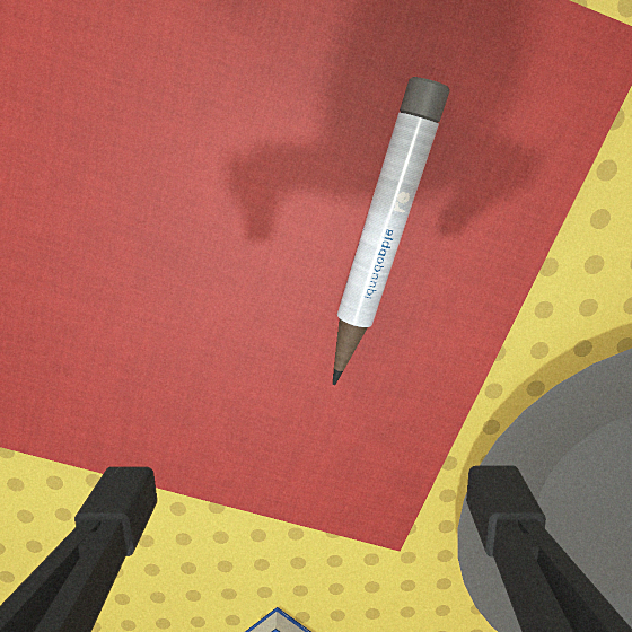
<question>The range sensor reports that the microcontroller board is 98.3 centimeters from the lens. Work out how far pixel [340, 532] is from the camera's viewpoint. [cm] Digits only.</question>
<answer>28.2</answer>
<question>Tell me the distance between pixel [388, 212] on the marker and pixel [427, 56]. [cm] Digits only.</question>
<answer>6.1</answer>
